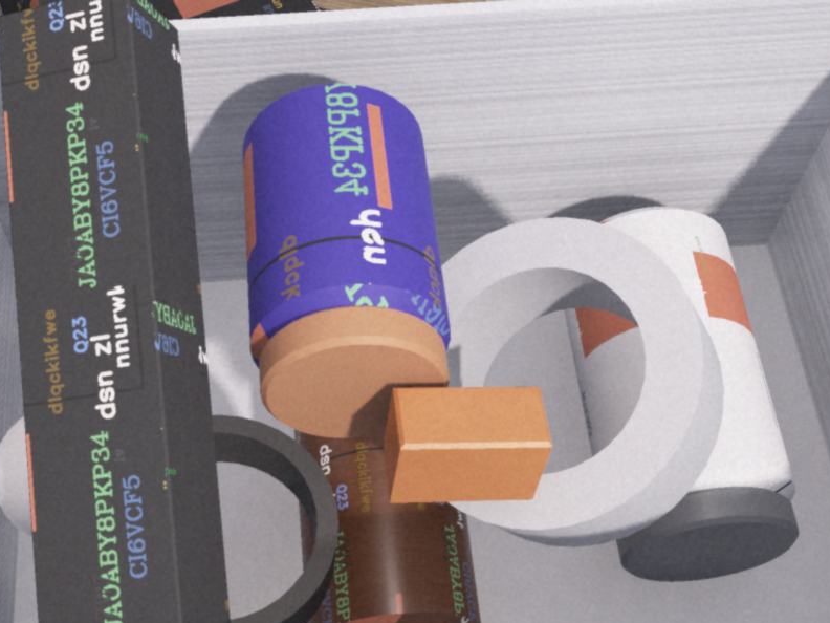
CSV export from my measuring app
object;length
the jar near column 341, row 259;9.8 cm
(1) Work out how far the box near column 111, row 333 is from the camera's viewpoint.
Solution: 27.4 cm
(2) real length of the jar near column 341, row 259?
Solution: 9.8 cm
